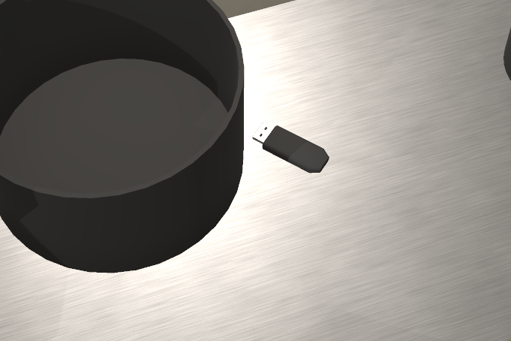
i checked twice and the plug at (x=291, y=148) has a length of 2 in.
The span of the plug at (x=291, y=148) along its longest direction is 2 in.
